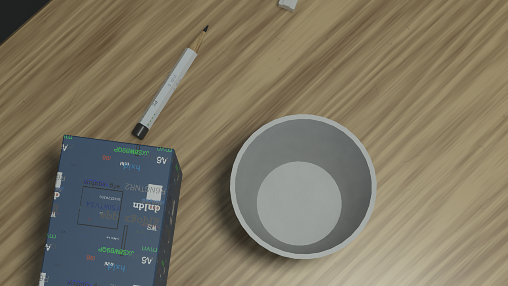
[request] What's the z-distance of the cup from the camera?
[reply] 84.4cm.
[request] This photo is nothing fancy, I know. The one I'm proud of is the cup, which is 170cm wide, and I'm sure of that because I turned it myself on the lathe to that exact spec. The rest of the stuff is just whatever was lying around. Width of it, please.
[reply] 170cm can't be right. It looks like about 9cm.
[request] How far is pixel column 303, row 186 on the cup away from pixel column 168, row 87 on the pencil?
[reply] 11.5cm.
